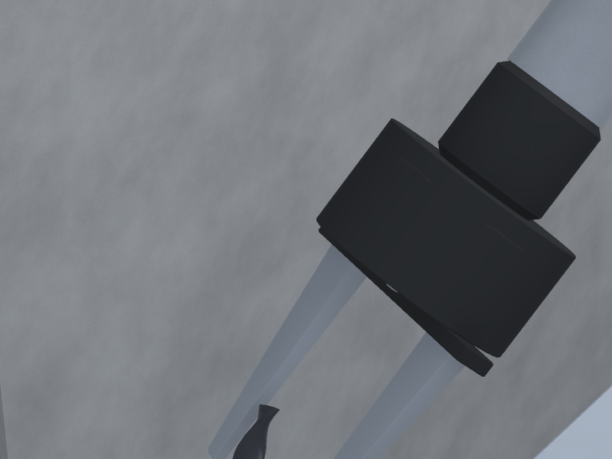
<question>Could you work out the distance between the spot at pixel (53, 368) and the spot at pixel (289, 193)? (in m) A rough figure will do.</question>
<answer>0.19 m</answer>
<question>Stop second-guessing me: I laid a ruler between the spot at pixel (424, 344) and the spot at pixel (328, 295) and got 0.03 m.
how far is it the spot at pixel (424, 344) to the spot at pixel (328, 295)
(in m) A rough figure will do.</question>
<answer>0.03 m</answer>
